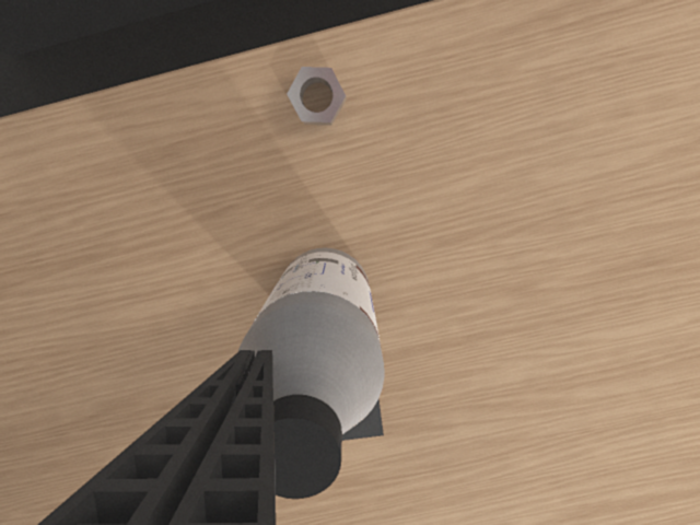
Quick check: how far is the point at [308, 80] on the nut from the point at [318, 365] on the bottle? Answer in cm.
roughly 18.3 cm
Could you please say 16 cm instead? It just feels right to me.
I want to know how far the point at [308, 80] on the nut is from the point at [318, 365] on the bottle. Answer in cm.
roughly 18.3 cm
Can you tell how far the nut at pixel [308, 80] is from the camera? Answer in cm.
roughly 24.3 cm
